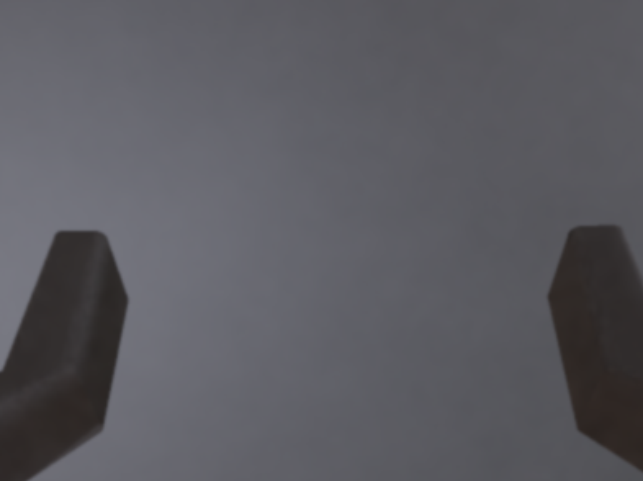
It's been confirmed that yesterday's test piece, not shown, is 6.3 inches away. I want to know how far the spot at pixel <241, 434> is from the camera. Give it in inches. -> 16.7 inches.
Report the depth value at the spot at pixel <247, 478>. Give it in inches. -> 17.1 inches.
